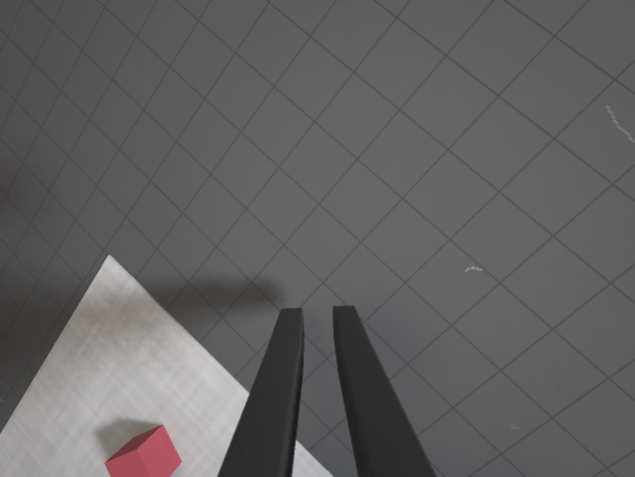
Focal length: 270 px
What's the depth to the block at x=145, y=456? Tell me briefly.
The block at x=145, y=456 is at a depth of 5.4 inches.
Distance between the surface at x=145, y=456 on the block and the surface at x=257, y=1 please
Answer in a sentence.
The vector from the surface at x=145, y=456 on the block to the surface at x=257, y=1 has a length of 8.8 inches.
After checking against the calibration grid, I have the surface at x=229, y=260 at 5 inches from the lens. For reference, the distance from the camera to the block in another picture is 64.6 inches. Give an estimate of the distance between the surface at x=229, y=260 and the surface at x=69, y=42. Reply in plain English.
Straight-line distance, the surface at x=229, y=260 to the surface at x=69, y=42: 5.5 inches.
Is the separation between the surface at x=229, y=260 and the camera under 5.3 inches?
yep
